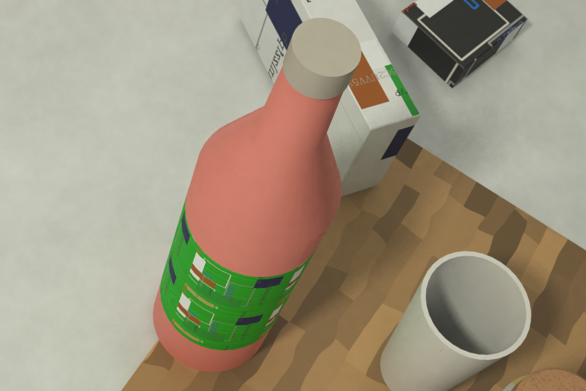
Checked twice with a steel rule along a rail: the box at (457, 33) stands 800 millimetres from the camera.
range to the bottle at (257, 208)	492 millimetres.
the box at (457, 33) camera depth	800 millimetres.
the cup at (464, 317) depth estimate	659 millimetres.
